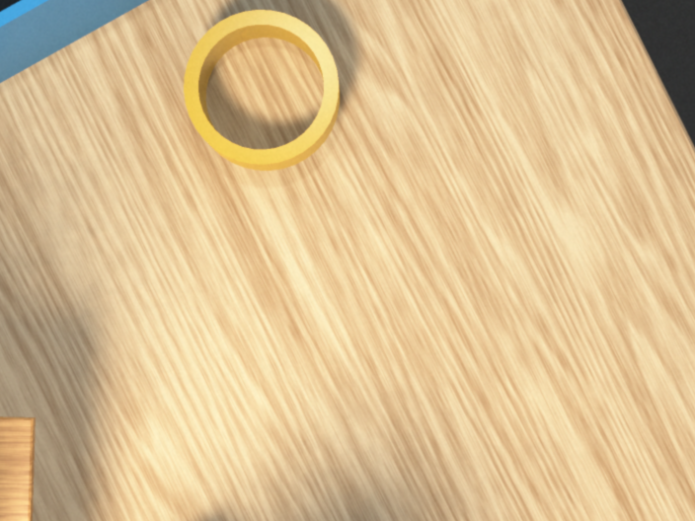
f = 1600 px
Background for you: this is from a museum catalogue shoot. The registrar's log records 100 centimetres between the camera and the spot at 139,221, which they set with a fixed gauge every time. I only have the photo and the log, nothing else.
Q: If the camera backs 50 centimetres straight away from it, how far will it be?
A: 150 centimetres
